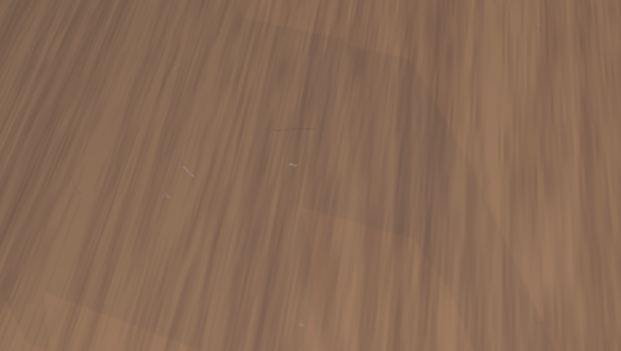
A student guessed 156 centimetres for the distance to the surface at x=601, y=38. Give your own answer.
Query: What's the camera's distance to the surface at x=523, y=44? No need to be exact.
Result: Close to 24 centimetres.
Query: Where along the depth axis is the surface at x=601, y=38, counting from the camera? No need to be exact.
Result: Its depth is about 23 centimetres.
